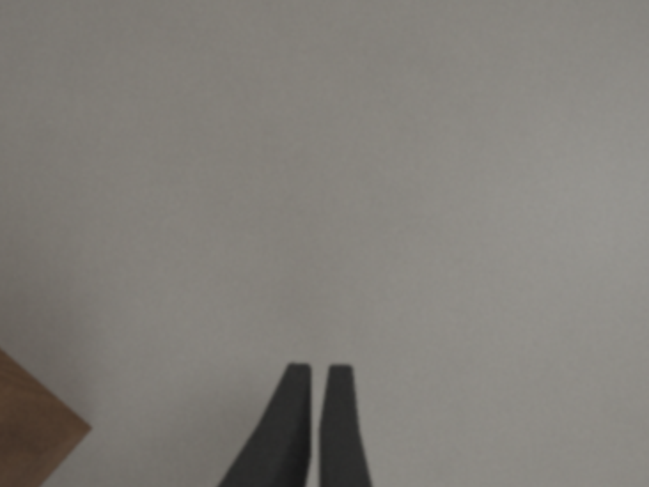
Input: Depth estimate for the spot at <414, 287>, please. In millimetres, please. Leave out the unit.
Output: 143
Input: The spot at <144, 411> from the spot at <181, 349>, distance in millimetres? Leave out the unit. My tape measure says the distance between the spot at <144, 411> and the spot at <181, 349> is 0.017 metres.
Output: 17
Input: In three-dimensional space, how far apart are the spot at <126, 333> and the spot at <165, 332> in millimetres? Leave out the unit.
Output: 9
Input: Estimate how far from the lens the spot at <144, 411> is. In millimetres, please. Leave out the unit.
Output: 143
